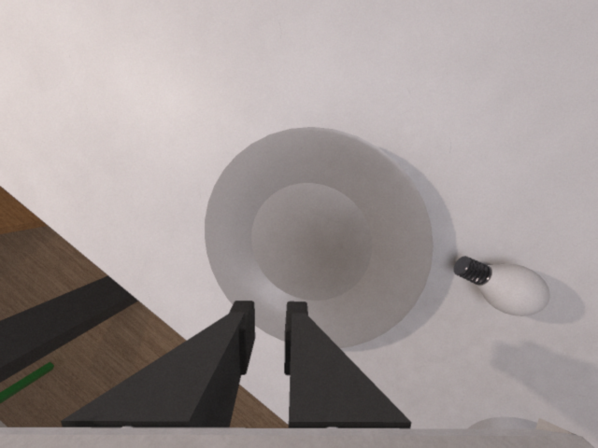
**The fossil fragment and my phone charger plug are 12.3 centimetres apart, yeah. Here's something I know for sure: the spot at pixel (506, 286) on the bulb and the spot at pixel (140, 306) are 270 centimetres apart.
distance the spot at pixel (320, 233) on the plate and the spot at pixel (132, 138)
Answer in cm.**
30.7 centimetres

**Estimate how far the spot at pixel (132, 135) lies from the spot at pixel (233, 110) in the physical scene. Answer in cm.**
16.8 centimetres

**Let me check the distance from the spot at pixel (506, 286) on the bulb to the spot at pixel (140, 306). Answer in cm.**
270 centimetres

